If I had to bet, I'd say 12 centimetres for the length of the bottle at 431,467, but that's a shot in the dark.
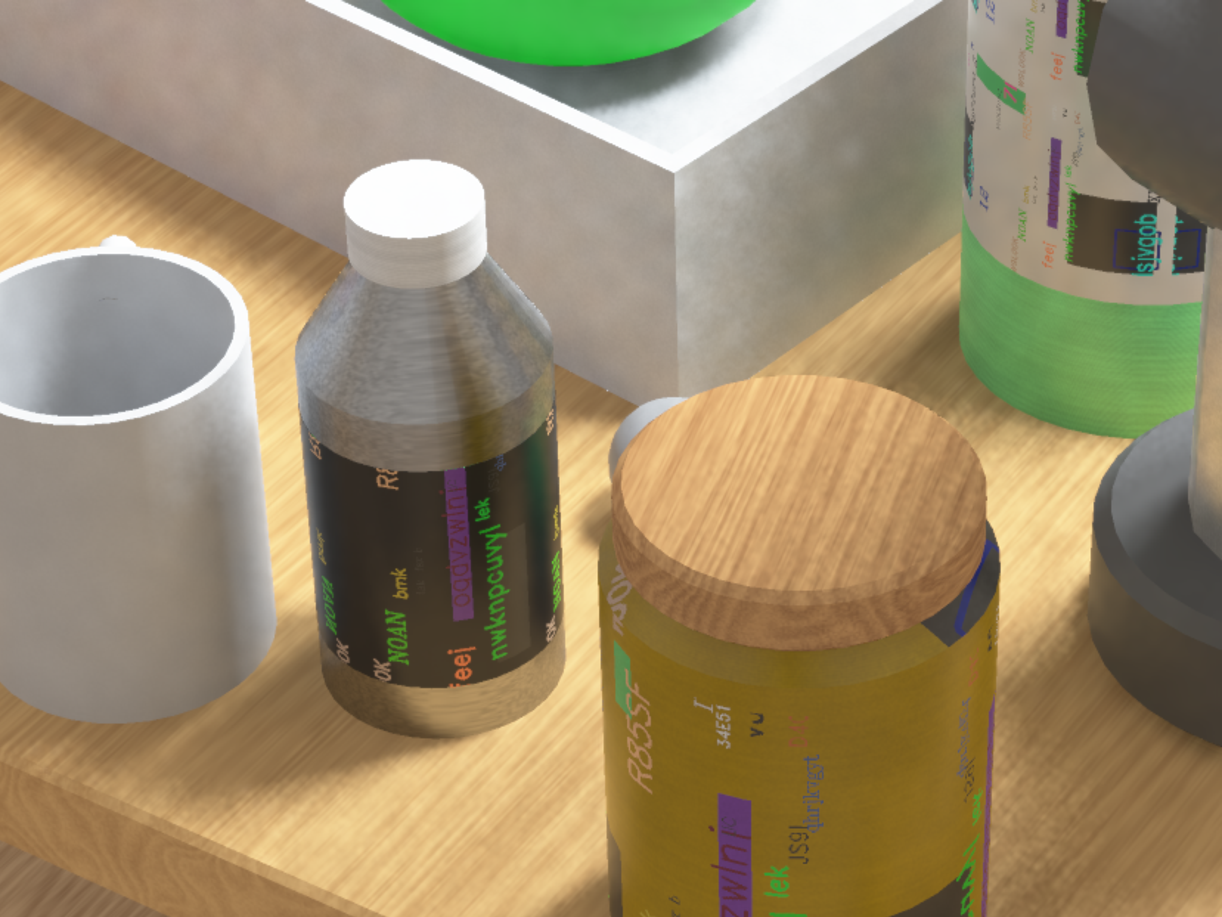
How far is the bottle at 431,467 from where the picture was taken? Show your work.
Real size ≈ 13.4 cm
Endpoints: (414, 161), (444, 736)
Size in pixels = √((444 − 414)² + (736 − 161)²) = 576 px
Focal length ≈ 4260 px
Depth = focal length × real size ÷ size in pixels = 4260 × 13.4 ÷ 576 = 99.1 cm
